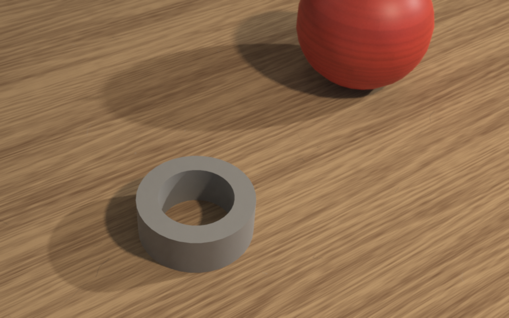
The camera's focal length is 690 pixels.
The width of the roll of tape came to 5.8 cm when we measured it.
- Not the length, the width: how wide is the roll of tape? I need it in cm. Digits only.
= 5.8
